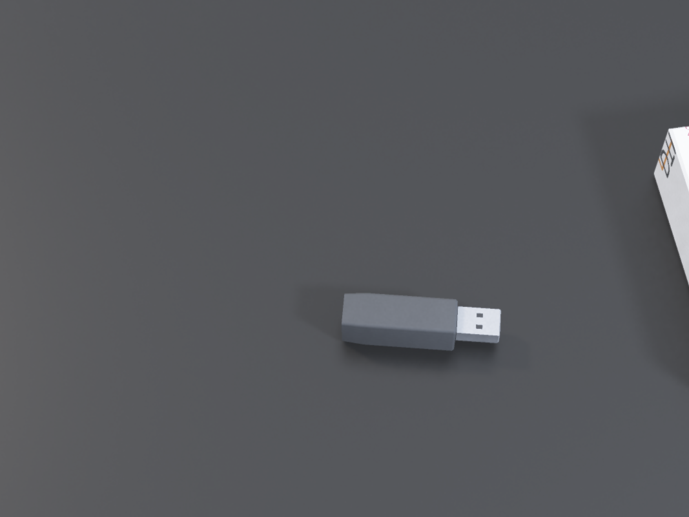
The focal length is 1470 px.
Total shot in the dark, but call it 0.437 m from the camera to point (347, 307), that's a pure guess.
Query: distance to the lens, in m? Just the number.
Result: 0.401
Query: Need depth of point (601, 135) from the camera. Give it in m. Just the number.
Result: 0.441
